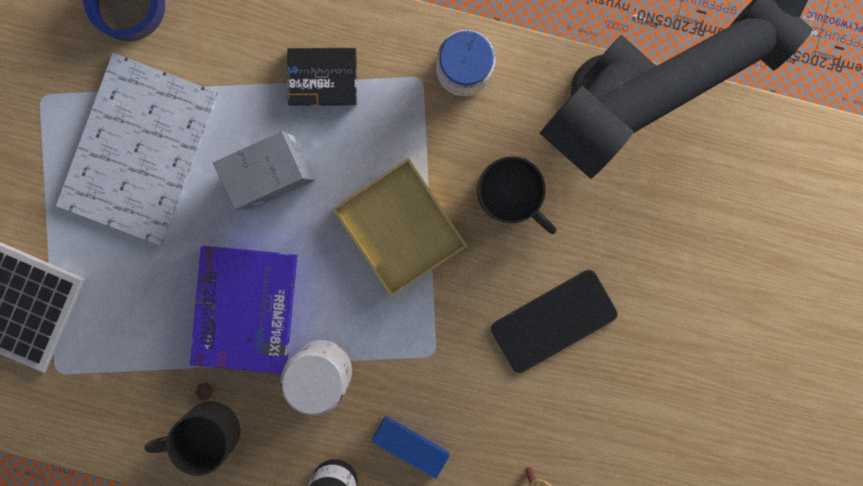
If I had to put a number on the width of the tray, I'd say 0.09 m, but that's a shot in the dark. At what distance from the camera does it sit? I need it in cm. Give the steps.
Actual span ≈ 11.6 cm
Endpoints: (362, 252), (438, 201)
Apparent span = √((438 − 362)² + (252 − 201)²) = 92 px
Focal length ≈ 1400 px
Depth = focal length × actual span ÷ apparent span = 1400 × 11.6 ÷ 92 = 176.5 cm
